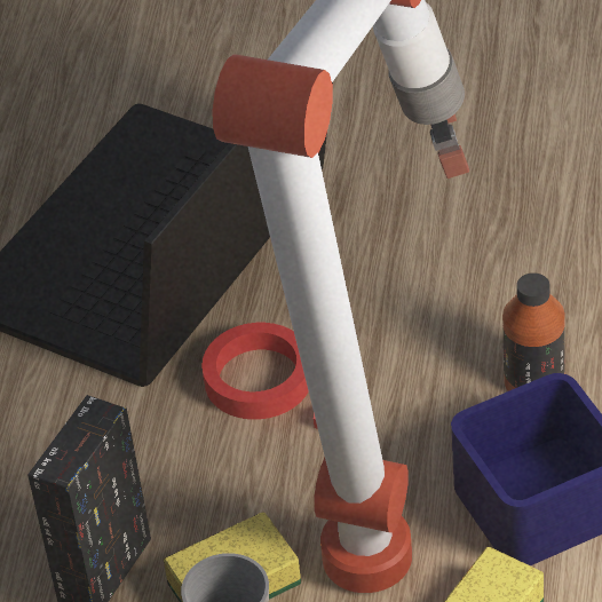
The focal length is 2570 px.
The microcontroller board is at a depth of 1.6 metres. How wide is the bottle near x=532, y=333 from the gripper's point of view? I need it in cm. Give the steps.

Distance from the camera ≈ 235.1 cm
Edge pixels: (502, 332), (564, 330)
Apparent size = √((564 − 502)² + (332 − 330)²) = 62 px
Real size = distance from the camera × apparent size ÷ focal length = 235.1 × 62 ÷ 2570 = 5.7 cm
